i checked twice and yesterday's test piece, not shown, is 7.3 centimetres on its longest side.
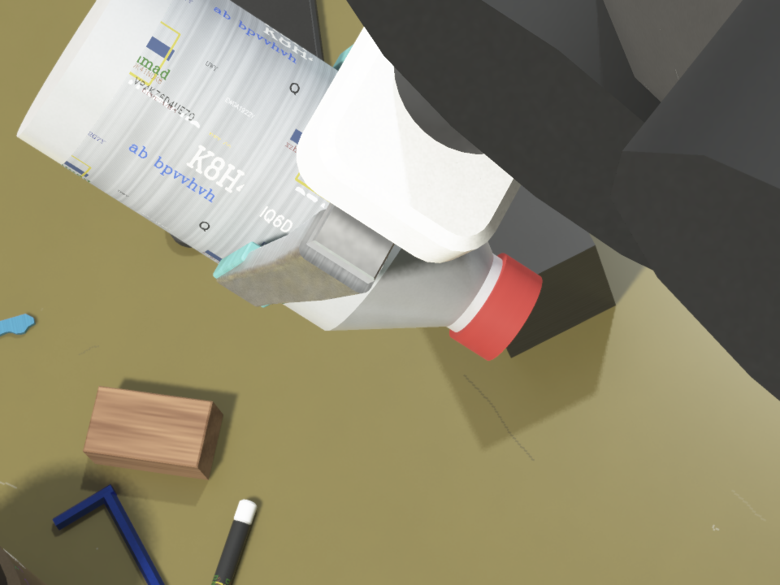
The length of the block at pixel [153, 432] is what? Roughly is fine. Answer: 5 centimetres or so.
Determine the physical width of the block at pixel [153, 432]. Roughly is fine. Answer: Maybe 3 centimetres.
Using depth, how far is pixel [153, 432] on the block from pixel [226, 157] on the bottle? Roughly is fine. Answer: It's about 35 centimetres.
